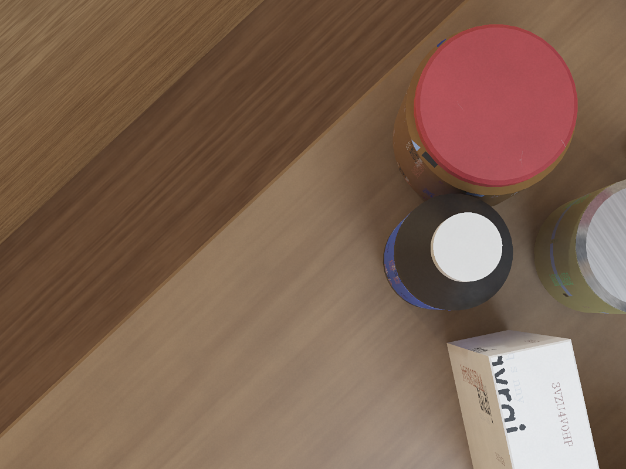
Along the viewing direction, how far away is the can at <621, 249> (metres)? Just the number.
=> 0.58
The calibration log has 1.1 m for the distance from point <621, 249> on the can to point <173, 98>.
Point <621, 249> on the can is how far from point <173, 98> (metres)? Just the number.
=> 1.1
